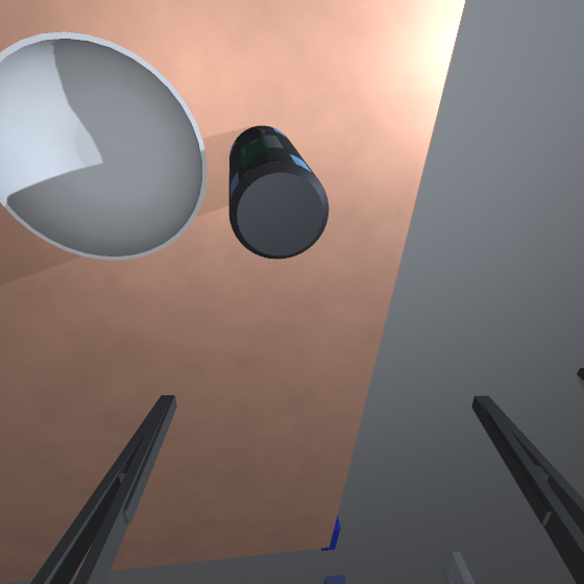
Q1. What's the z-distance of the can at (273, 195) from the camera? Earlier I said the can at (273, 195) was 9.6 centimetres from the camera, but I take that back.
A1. Measured from the camera, the can at (273, 195) is 19.3 centimetres away.

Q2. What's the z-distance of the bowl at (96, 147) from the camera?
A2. The bowl at (96, 147) has a depth from the camera of 28.7 centimetres.

